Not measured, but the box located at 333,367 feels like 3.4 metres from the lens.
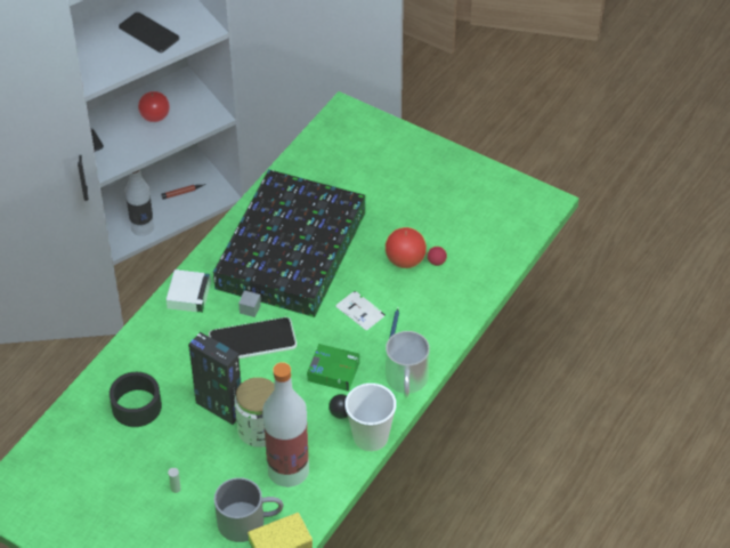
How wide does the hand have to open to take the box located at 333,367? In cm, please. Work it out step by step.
Distance from the camera ≈ 341.4 cm
Opposite edges: (312, 362), (355, 372)
Span in the image = √((355 − 312)² + (372 − 362)²) = 44 px
Focal length ≈ 1820 px
Real span = distance from the camera × span in the image / focal length = 341.4 × 44 / 1820 = 8.3 cm
